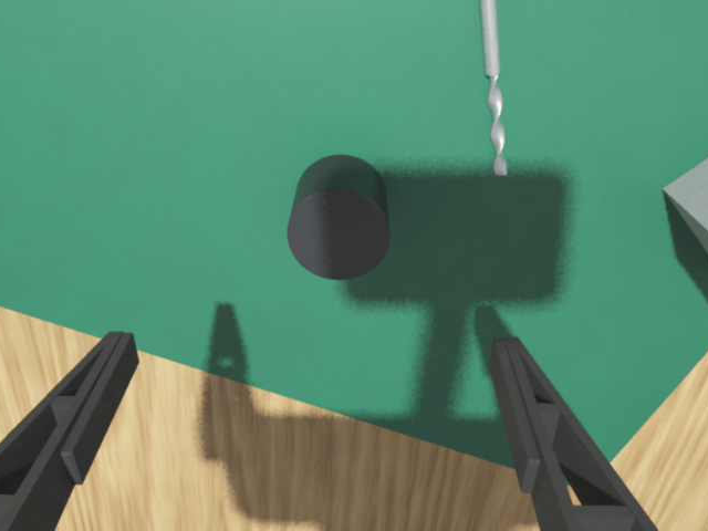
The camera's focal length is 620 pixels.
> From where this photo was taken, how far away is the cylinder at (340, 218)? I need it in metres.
around 0.168 meters
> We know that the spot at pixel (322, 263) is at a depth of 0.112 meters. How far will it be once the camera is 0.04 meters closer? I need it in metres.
0.072 meters
